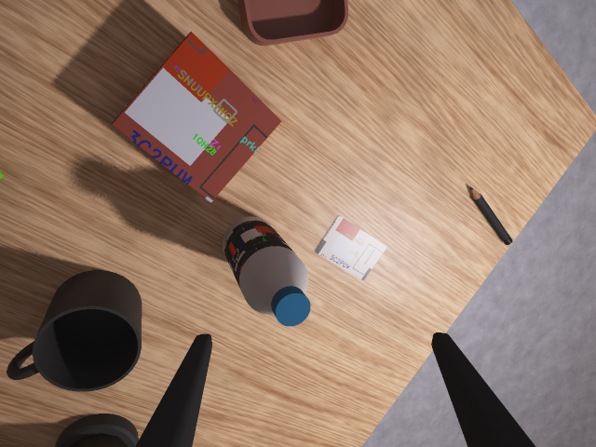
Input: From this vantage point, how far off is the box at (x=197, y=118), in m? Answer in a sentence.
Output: Along the camera's viewing axis, the box at (x=197, y=118) is 0.375m out.
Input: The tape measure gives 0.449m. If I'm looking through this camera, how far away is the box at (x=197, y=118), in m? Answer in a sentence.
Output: The box at (x=197, y=118) is at a depth of 0.449m.
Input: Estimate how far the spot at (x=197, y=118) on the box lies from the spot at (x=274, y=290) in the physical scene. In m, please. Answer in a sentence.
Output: The direct distance between the spot at (x=197, y=118) on the box and the spot at (x=274, y=290) works out to 0.198m.
